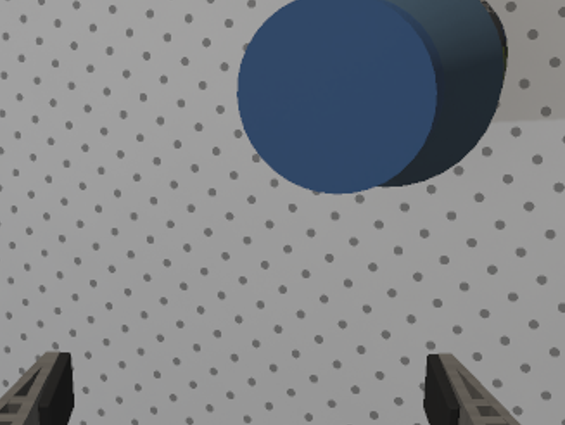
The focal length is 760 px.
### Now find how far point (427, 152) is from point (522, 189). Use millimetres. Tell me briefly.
approx 124mm

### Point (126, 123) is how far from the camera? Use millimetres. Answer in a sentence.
I'd say 284mm.

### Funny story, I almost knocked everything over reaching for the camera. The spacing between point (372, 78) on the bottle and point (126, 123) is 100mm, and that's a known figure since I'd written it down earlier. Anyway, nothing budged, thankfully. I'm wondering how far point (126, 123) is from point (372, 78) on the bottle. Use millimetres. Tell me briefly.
100mm

